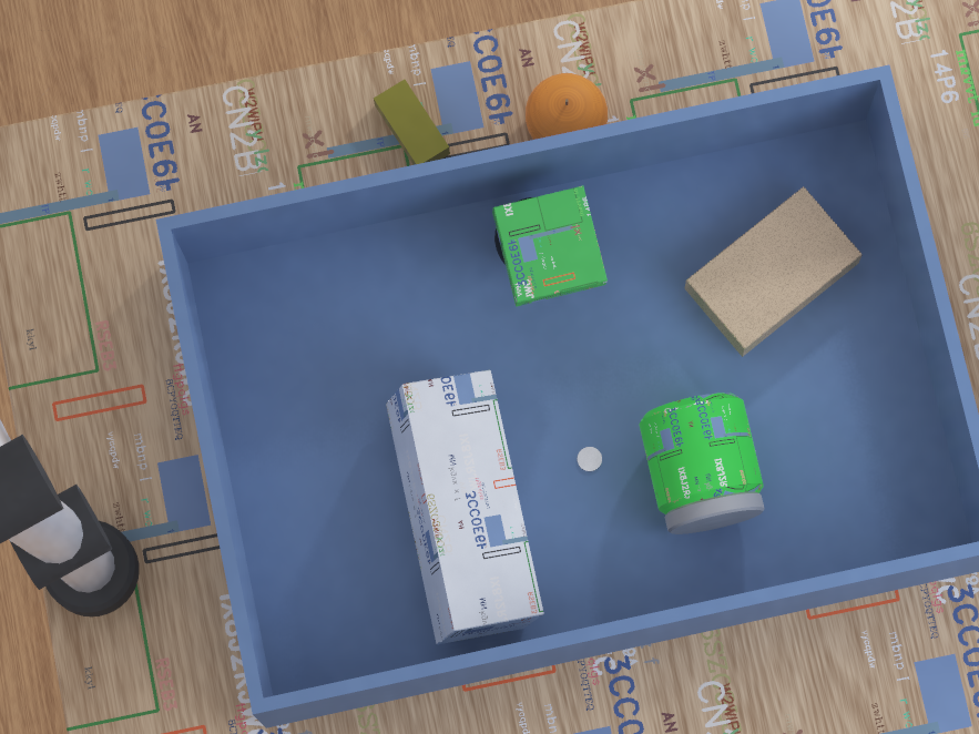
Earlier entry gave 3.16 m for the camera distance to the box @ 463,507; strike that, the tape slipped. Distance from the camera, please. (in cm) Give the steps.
Actual size ≈ 8.8 cm
Edges: (410, 517), (517, 494)
Apparent size = sqrt((517 - 410)^2 + (517 - 494)^2) = 109 px
Focal length ≈ 3140 px
Depth = focal length * actual size / apparent size = 3140 * 8.8 / 109 = 253.5 cm
